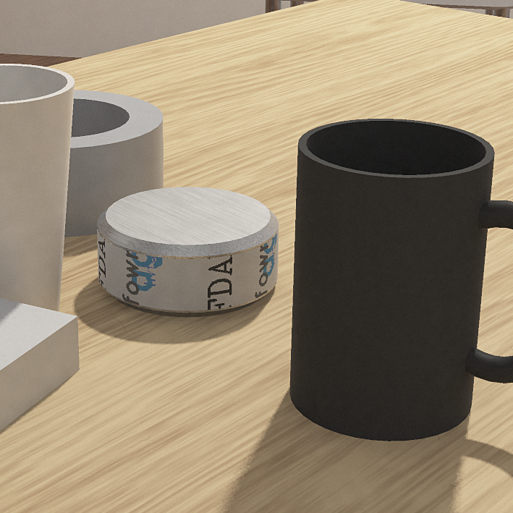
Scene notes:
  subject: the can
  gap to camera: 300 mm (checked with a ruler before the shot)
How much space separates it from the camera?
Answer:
300 mm
